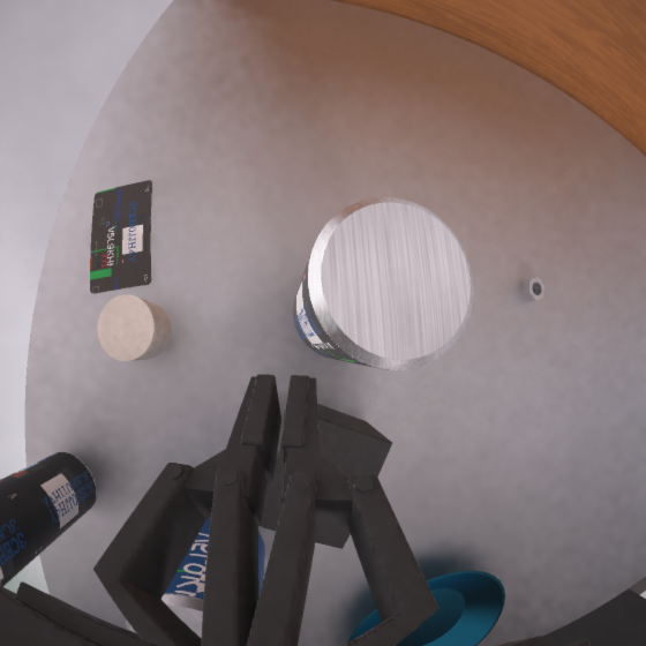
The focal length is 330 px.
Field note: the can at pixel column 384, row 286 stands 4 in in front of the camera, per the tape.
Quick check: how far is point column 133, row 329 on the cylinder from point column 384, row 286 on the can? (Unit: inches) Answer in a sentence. A string stretched from point column 133, row 329 on the cylinder to point column 384, row 286 on the can would measure 5.4 in.
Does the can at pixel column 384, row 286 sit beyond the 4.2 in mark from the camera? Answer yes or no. No
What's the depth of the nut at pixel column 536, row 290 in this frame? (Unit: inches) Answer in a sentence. The depth of the nut at pixel column 536, row 290 is 9.1 in.
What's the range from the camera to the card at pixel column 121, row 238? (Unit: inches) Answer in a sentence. The camera depth at the card at pixel column 121, row 238 is 7.6 in.
